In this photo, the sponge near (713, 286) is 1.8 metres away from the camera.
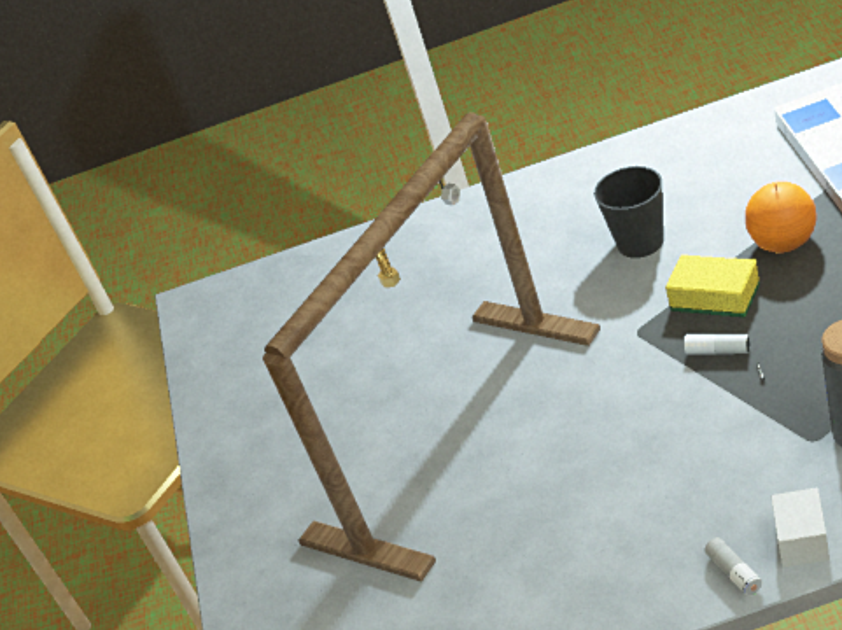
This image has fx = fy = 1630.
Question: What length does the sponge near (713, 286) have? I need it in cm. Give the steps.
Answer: Depth = 180.0 cm (your figure)
Edges: (668, 282), (757, 289)
Size in the image = sqrt((757 - 668)^2 + (289 - 282)^2) = 89 px
Actual size = depth * size in the image / focal length = 180.0 * 89 / 1630 = 9.8 cm
